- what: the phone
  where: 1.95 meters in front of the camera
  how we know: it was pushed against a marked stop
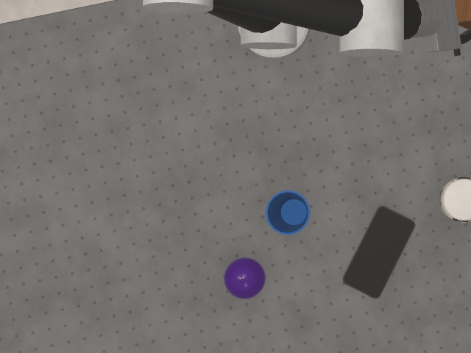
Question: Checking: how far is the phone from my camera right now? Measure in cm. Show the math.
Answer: Distance from the camera = 195.0 cm, as given
No estimate is needed, so the answer is 195.0 cm.
